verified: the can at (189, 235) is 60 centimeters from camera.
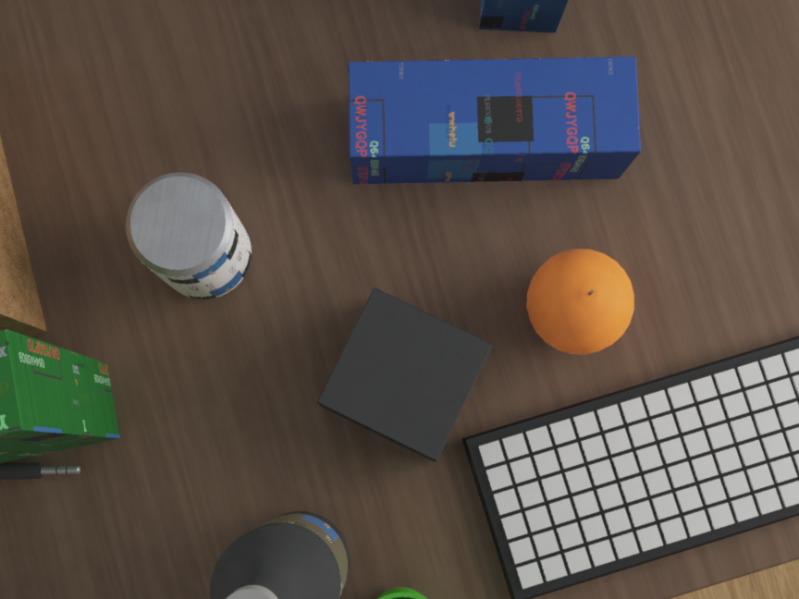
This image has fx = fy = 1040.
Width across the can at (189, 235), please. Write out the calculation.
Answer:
Depth ≈ 60.0 cm (your figure)
Endpoints: (154, 272), (226, 200)
Span in the image = sqrt((226 - 154)^2 + (272 - 200)^2) = 102 px
Real span = depth * span in the image / focal length = 60.0 * 102 / 1040 = 5.9 cm
